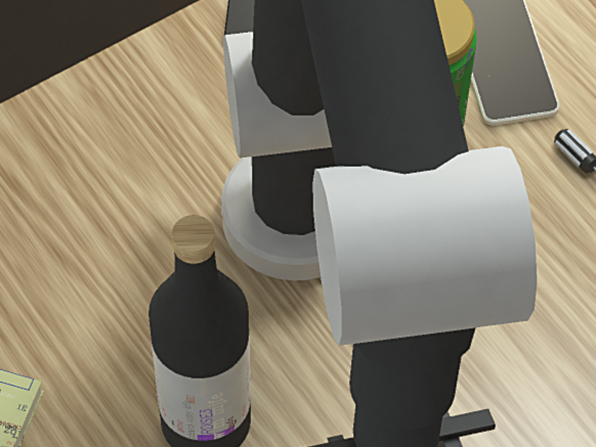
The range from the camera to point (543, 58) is 178.1 cm.
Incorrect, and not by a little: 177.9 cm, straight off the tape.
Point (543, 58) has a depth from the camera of 177.9 cm.
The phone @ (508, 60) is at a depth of 177.7 cm.
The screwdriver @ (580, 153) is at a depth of 171 cm.
